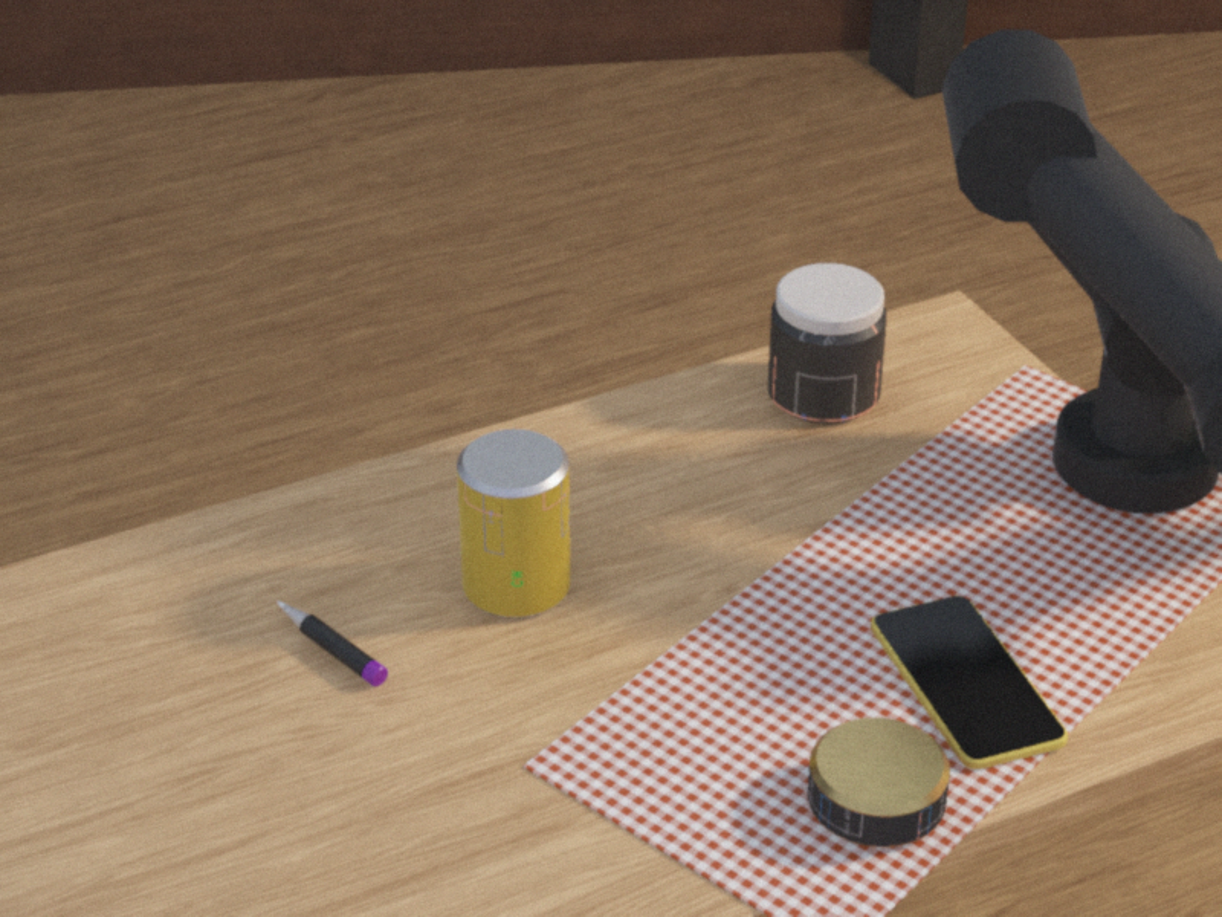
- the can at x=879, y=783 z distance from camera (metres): 1.44
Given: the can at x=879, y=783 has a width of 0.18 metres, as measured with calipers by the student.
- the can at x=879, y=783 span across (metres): 0.18
